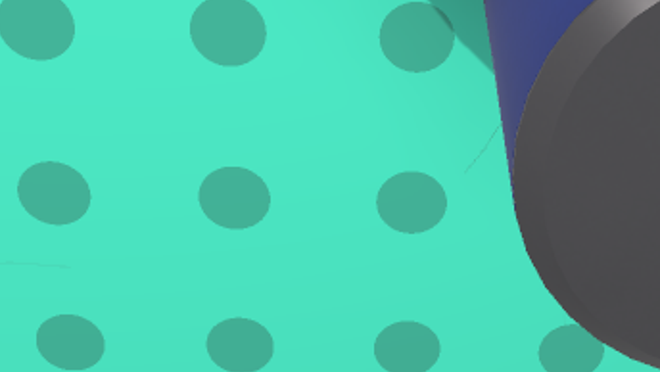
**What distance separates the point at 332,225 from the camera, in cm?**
About 29 cm

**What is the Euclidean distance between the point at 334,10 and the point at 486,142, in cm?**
About 4.9 cm

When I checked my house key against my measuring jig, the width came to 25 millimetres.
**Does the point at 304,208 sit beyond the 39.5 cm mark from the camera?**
No

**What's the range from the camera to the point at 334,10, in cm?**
About 26.4 cm

